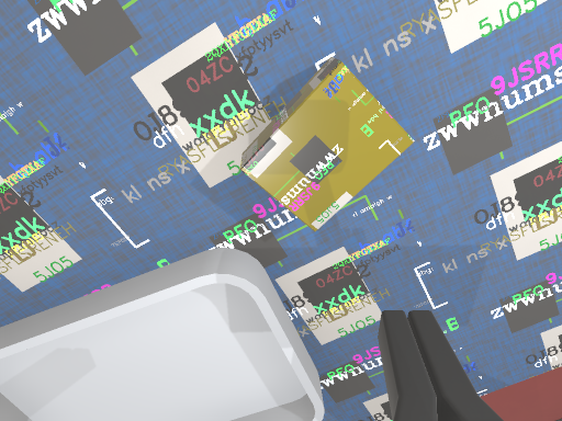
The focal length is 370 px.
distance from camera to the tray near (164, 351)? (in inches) 11.6 inches
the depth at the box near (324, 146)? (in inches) 7.7 inches
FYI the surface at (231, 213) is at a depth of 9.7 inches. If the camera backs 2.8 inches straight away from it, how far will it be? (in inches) 12.5 inches
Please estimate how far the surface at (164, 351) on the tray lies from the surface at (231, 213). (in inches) 5.3 inches
